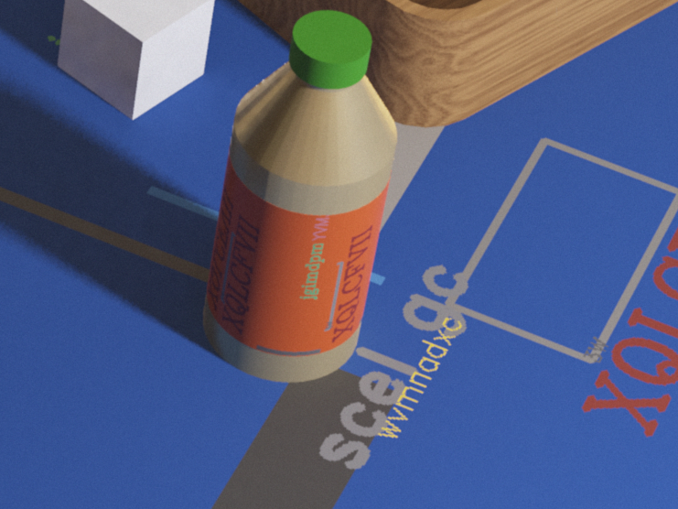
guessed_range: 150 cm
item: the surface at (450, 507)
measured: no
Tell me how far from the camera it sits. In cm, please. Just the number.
158
